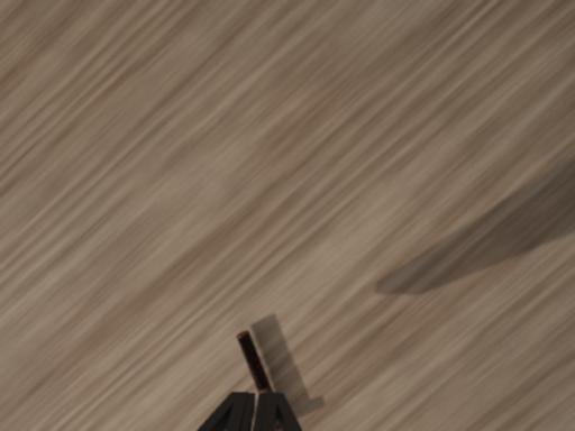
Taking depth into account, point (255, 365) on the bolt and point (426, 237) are 75 millimetres apart.
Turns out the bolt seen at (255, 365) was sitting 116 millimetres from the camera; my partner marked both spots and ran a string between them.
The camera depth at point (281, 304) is 121 millimetres.
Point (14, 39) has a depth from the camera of 118 millimetres.
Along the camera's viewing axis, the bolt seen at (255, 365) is 116 millimetres out.
